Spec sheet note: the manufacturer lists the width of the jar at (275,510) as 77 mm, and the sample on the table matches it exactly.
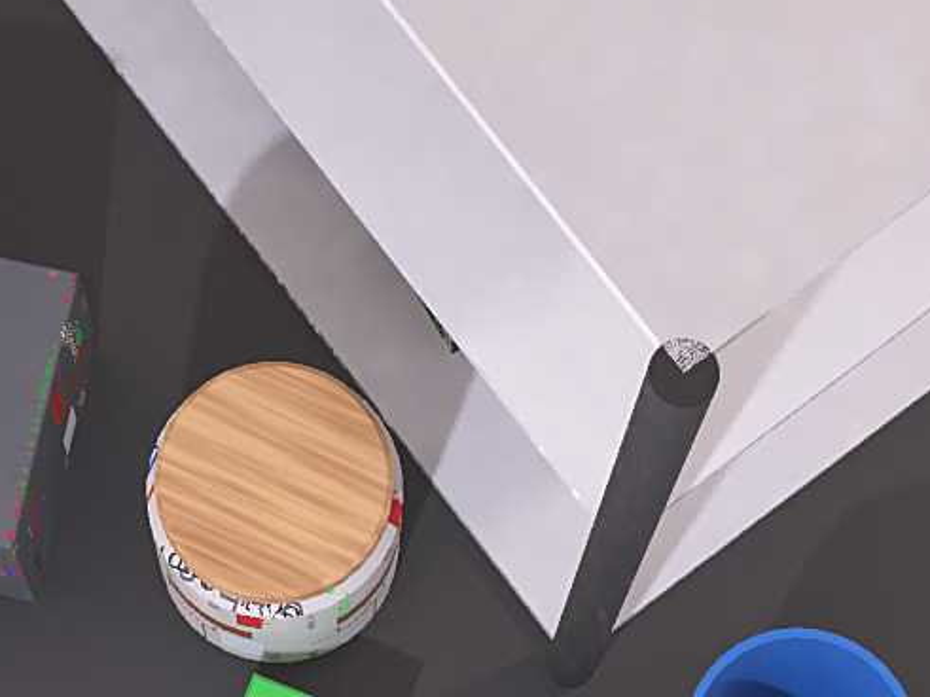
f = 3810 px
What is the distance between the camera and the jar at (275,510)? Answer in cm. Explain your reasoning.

Actual span ≈ 7.7 cm, as given
Opposite edges: (148, 512), (400, 512)
Apparent span = 400 - 148 = 252 px
Depth = focal length * actual span / apparent span = 3810 * 7.7 / 252 = 116.4 cm
